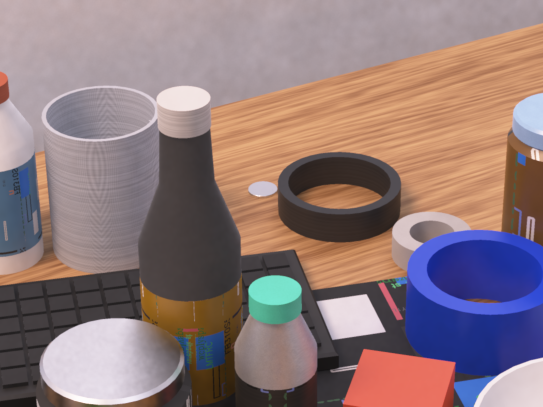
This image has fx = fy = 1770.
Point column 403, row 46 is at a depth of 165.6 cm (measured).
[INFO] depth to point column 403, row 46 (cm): 165.6
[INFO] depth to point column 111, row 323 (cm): 100.7
